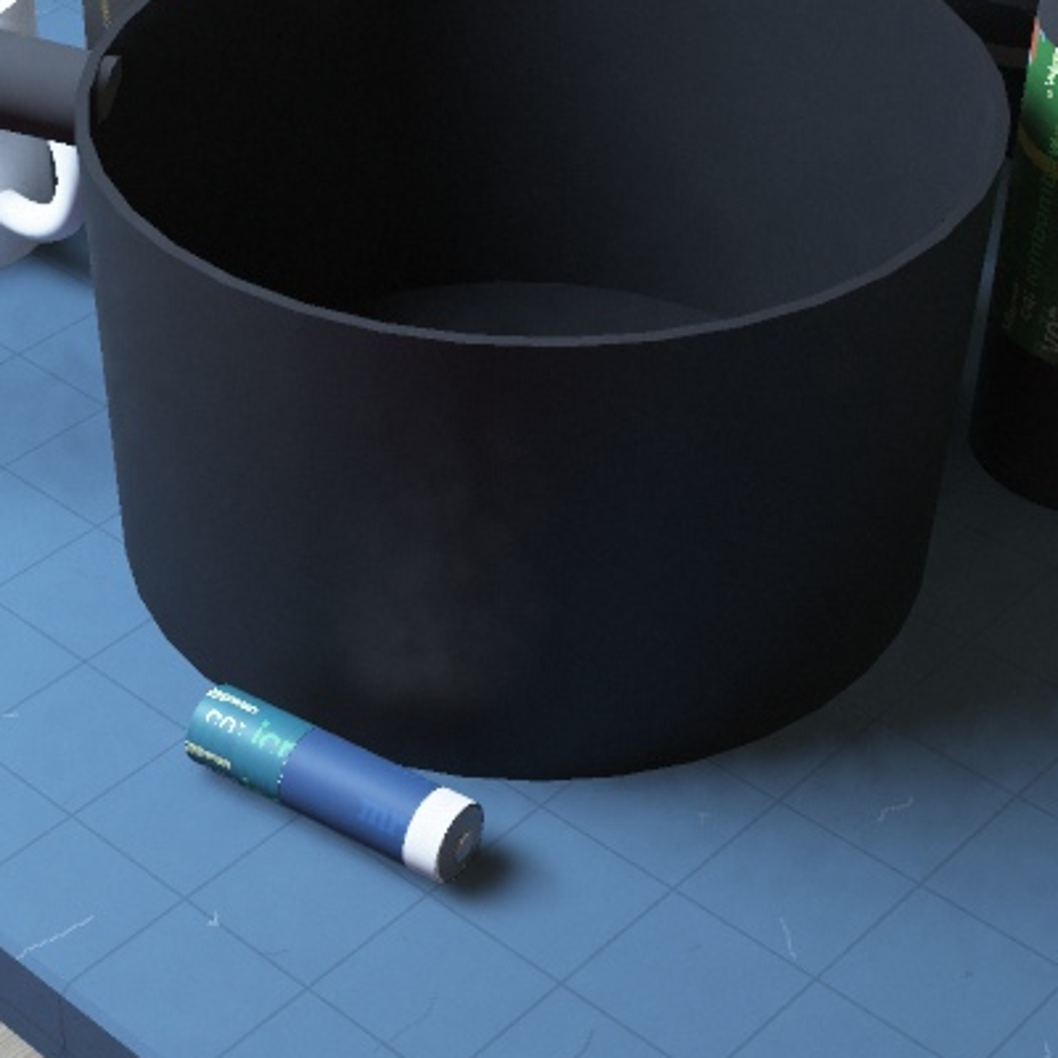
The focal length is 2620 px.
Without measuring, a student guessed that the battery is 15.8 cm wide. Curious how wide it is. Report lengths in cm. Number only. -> 1.8
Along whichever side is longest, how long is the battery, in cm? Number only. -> 6.8
